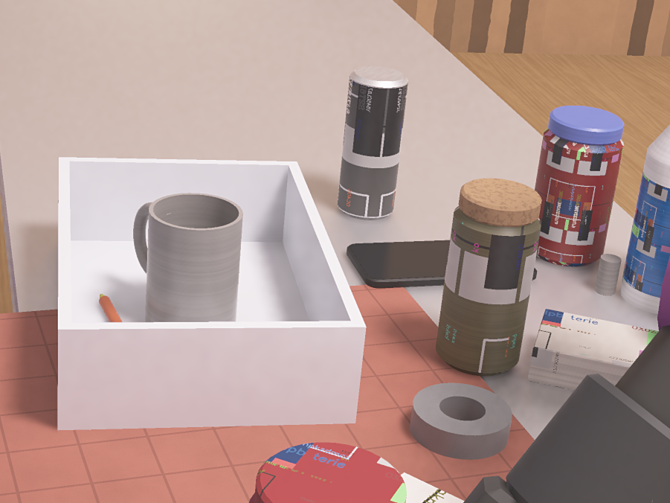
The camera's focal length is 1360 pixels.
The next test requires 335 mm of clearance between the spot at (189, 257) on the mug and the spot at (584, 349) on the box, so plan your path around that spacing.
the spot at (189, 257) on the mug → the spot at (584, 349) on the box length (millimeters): 297
